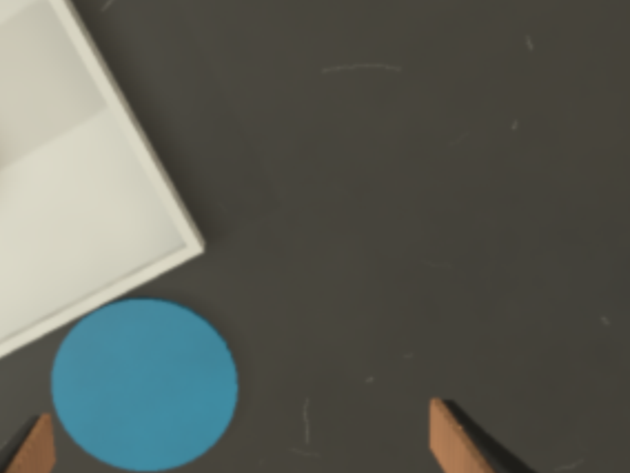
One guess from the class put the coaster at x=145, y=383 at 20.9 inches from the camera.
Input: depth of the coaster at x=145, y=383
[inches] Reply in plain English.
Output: 10.4 inches from the camera.
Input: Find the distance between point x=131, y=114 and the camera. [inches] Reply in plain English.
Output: Around 9.3 inches.
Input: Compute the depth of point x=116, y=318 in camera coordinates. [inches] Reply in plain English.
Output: That's 10 inches.
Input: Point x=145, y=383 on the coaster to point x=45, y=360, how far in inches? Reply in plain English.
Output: Roughly 2 inches in a straight line.
